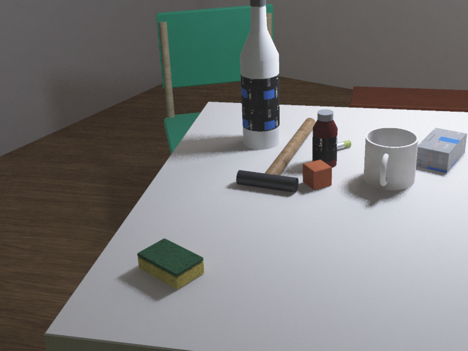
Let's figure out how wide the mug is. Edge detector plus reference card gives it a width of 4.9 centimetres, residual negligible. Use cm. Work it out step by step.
Real size: about 4.9 cm (from the question)
So the width is 4.9 cm.
